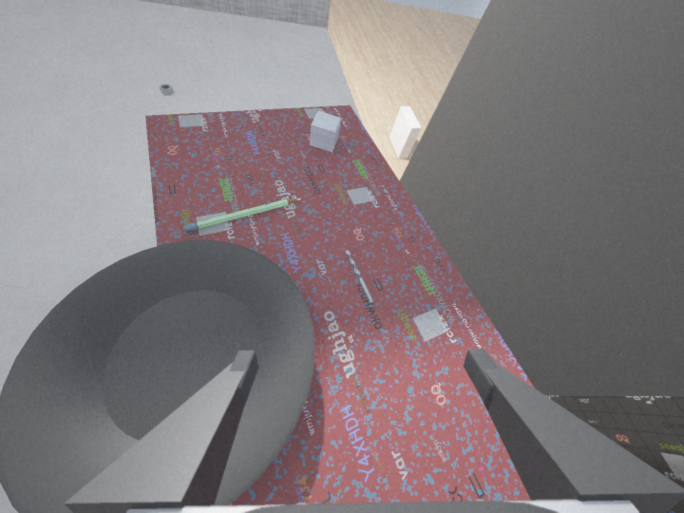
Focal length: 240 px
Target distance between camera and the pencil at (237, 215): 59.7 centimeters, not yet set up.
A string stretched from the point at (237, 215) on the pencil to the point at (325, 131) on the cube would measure 14.6 centimeters.
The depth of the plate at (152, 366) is 16.7 centimeters.
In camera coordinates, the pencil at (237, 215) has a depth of 23.5 centimeters.
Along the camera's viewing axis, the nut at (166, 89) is 30.6 centimeters out.
